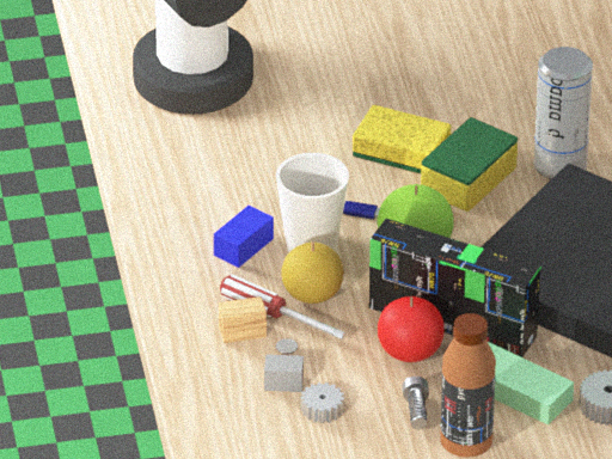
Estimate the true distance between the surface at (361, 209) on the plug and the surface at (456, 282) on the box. 0.21m
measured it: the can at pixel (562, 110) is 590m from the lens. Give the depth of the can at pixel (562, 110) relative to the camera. It looks closer to 4.16m, so I'd double-check that 590m.
